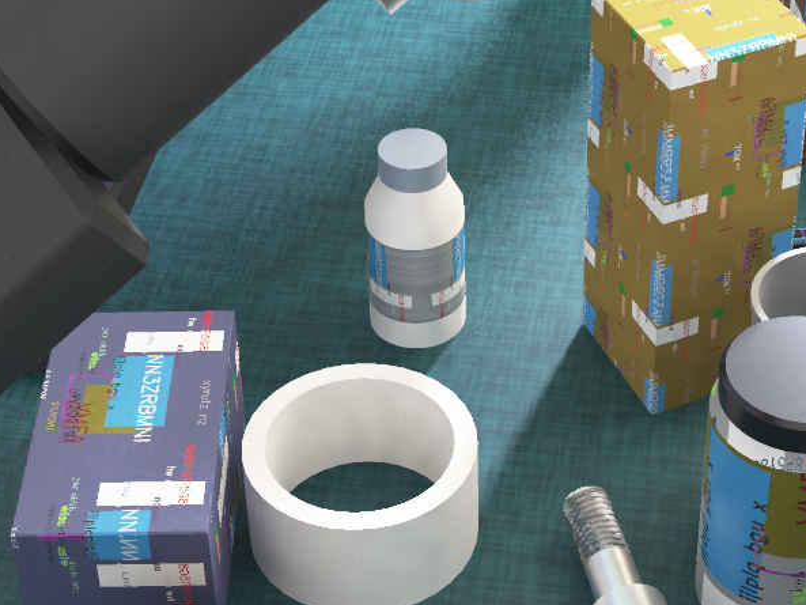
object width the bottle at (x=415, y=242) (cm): 4.3
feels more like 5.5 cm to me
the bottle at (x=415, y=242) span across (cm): 4.3
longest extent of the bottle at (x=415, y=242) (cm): 10.3
